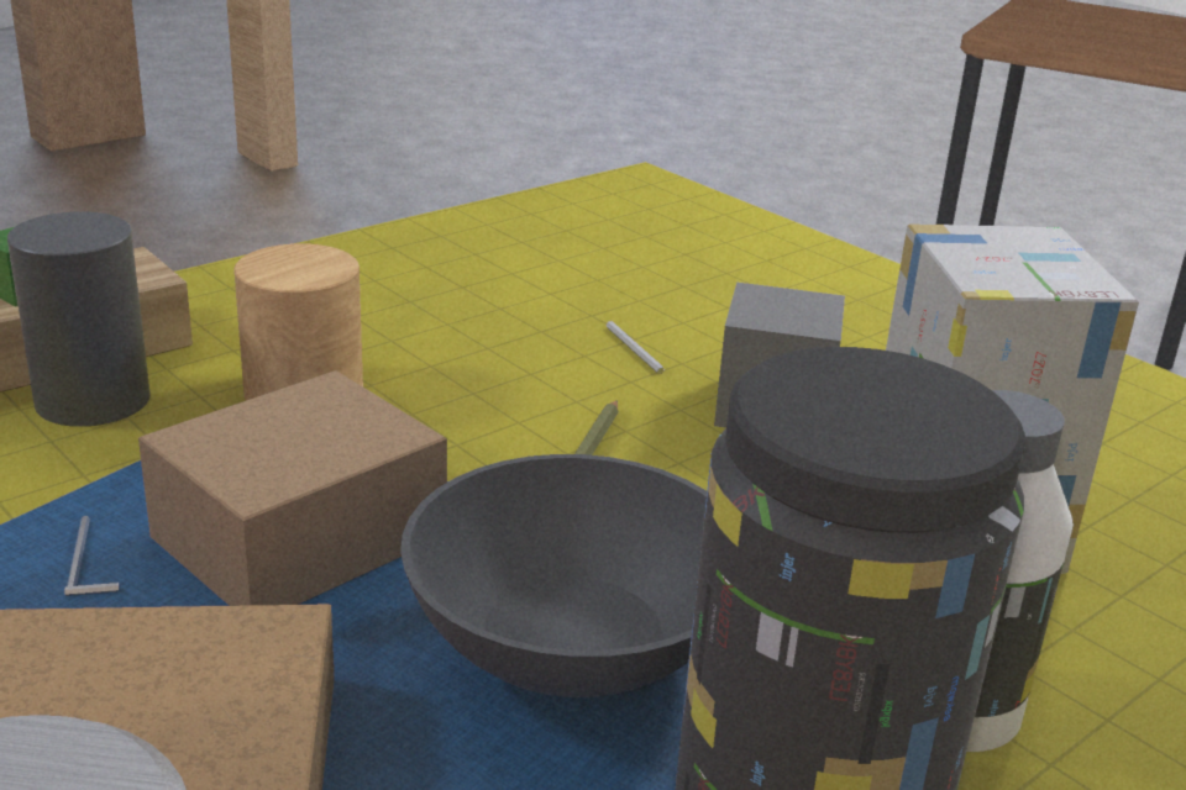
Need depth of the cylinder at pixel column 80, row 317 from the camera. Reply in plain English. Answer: Around 586 millimeters.
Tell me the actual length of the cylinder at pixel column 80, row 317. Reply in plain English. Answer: I'd put the cylinder at pixel column 80, row 317 at 96 millimeters.
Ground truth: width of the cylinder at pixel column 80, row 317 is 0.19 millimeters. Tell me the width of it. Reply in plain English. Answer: That 0.19 millimeters doesn't fit this picture. I'd estimate 49 millimeters.
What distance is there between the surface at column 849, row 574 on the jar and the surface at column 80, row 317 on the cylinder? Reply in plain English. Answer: 392 millimeters or so.
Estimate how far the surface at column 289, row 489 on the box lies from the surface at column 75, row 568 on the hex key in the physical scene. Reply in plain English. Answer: About 95 millimeters.
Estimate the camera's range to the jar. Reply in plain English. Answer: I'd estimate 327 millimeters.
